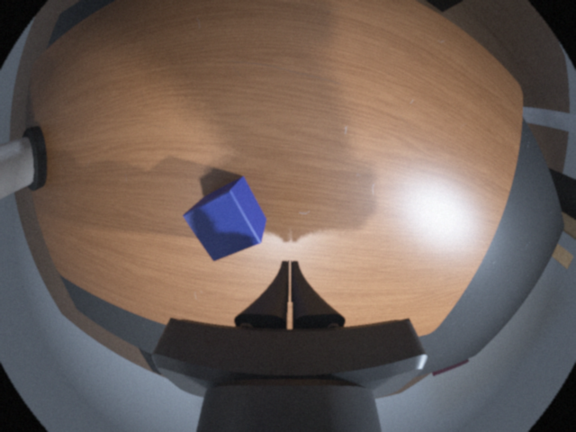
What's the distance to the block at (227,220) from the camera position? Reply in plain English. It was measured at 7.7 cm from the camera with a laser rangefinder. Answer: It's 7.7 cm away.
